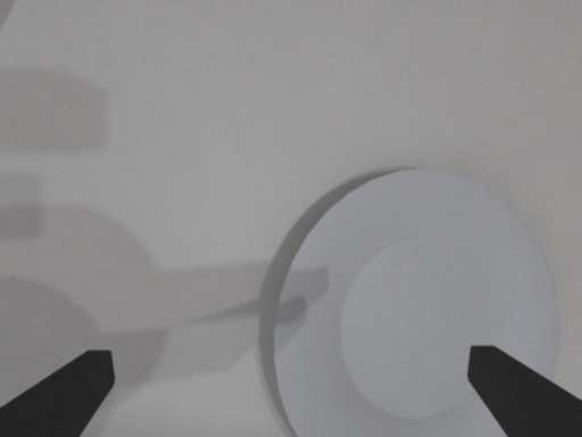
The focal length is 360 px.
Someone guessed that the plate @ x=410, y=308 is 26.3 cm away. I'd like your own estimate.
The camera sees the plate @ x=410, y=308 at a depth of 19.8 cm.
